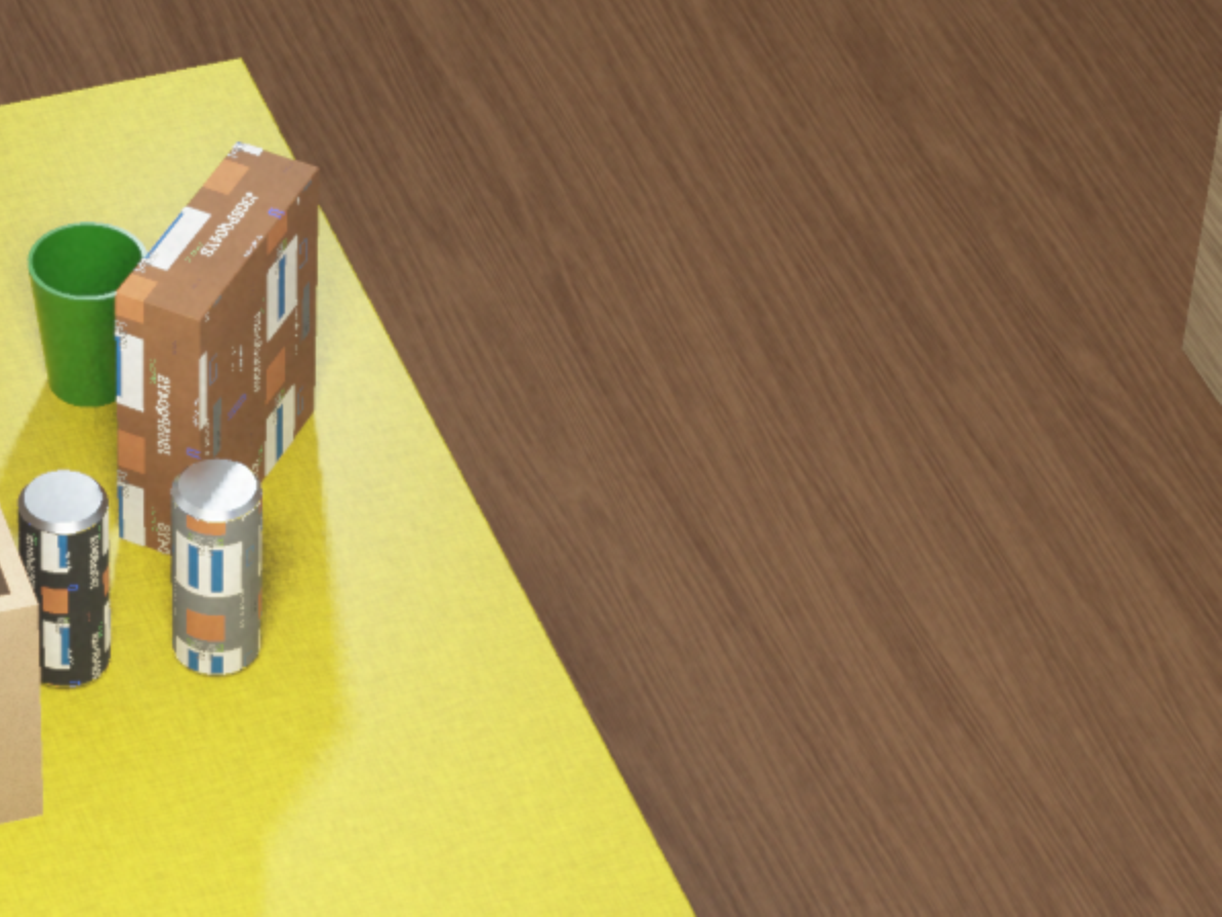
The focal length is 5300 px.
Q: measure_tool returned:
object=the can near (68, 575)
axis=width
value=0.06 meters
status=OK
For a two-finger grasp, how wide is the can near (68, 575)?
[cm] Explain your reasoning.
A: Real span = 6.0 cm (from the question)
Answer: 6.0 cm
